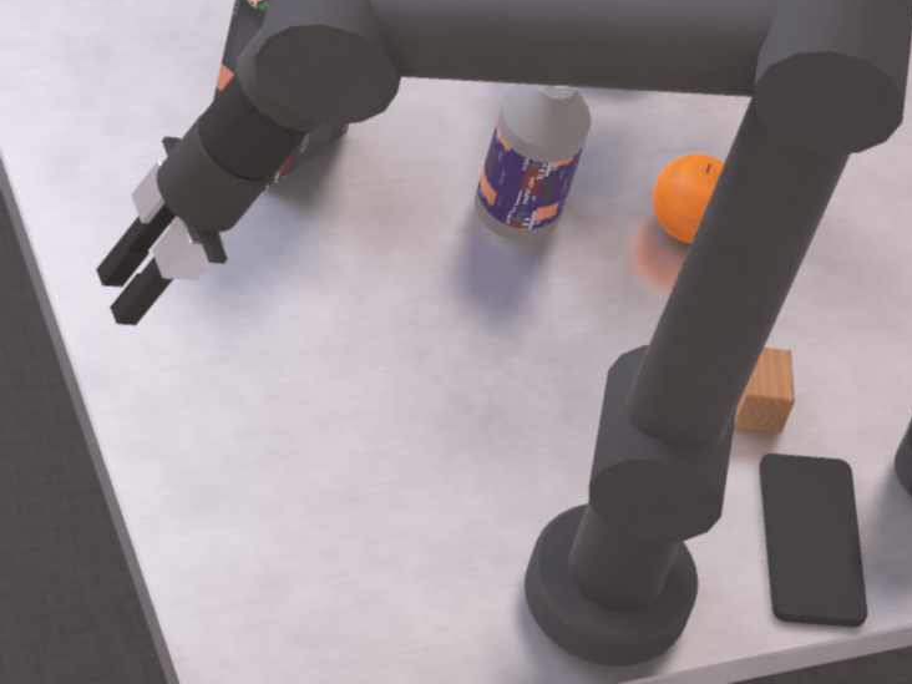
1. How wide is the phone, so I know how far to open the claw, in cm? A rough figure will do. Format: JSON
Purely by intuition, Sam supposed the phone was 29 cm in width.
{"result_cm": 7}
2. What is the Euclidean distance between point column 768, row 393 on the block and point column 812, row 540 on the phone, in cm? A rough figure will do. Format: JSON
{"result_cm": 11}
